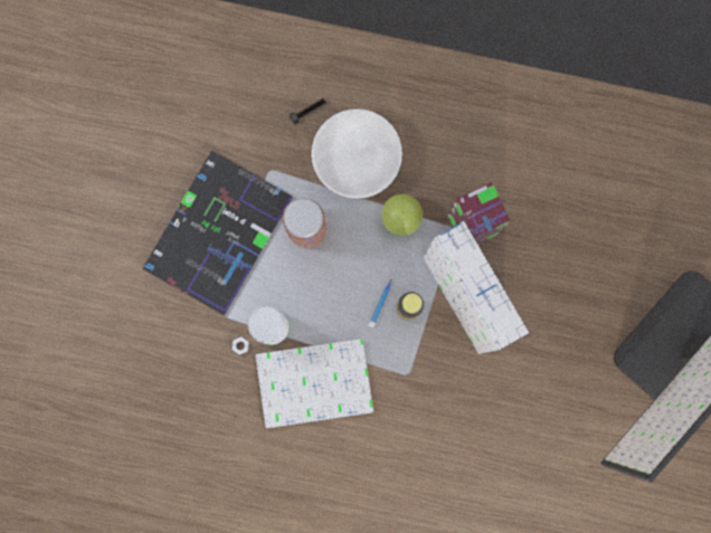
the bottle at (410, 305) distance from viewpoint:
2.01 m
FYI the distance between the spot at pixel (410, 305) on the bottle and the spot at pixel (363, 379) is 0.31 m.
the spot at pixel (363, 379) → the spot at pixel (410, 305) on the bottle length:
0.31 m
